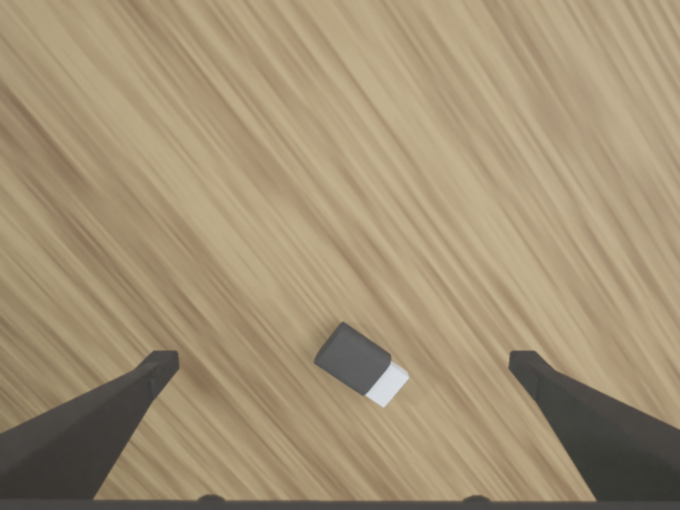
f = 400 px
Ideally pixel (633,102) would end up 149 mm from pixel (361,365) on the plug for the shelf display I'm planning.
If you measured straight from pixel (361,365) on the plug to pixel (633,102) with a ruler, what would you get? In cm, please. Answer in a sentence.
They're about 17.4 centimetres apart.
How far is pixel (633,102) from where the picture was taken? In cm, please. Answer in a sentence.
It's about 18.1 centimetres away.
